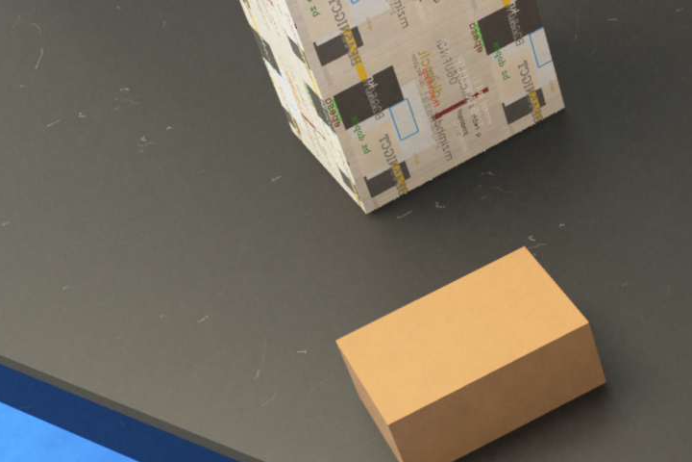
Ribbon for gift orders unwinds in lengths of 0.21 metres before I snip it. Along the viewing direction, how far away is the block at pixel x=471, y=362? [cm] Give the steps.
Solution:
Real size ≈ 6.5 cm
Endpoints: (370, 413), (577, 309)
Size in pixels = √((577 - 370)² + (413 - 309)²) = 232 px
Focal length ≈ 1660 px
Distance from the camera = focal length · real size / size in pixels = 1660 · 6.5 / 232 = 46.5 cm
